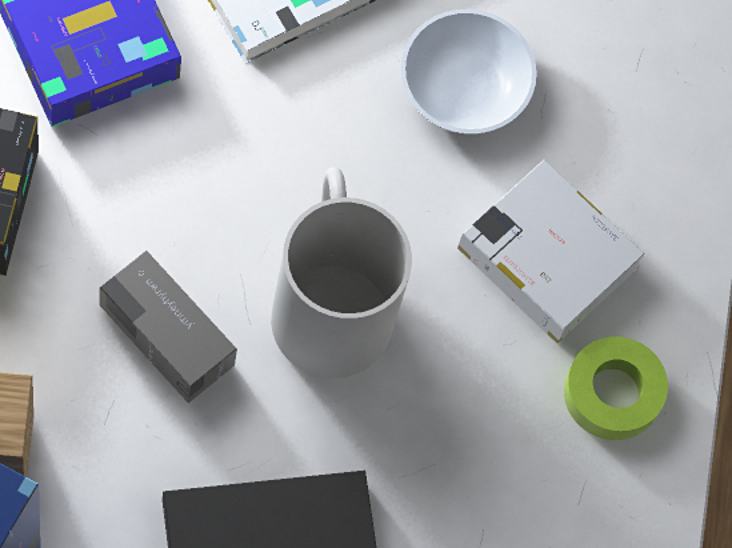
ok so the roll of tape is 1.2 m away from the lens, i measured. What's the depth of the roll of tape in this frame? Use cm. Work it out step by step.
Depth ≈ 120.0 cm (your figure)
No estimate is needed, so the answer is 120.0 cm.
